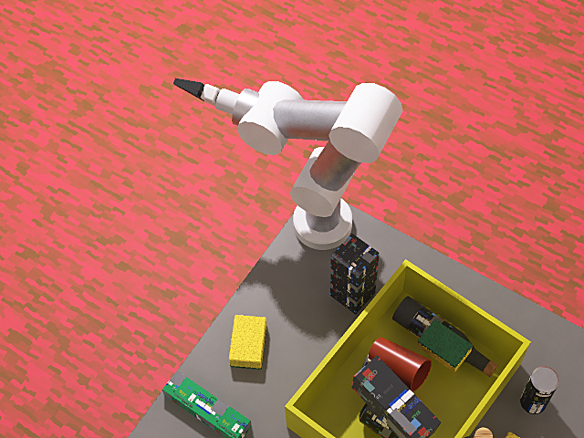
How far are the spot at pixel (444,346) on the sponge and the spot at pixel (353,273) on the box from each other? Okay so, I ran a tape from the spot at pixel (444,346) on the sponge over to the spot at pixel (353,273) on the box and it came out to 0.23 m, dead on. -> 0.23 m
